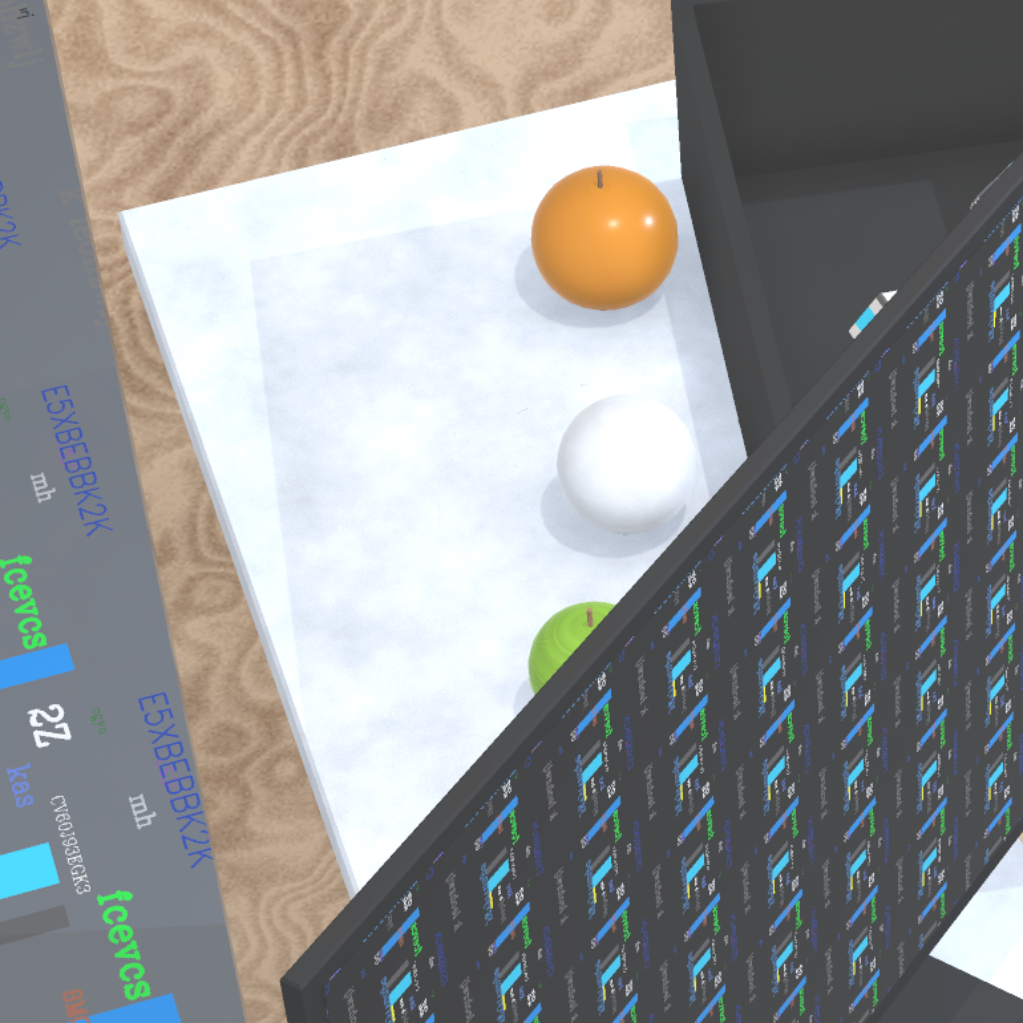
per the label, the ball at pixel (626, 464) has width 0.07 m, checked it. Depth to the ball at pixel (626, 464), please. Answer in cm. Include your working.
True size = 7.0 cm (given)
Edge pixels: (557, 464), (695, 464)
Size in the image = 695 − 557 = 138 px
Focal length ≈ 4120 px
Distance = focal length × true size / size in the image = 4120 × 7.0 / 138 = 209.0 cm
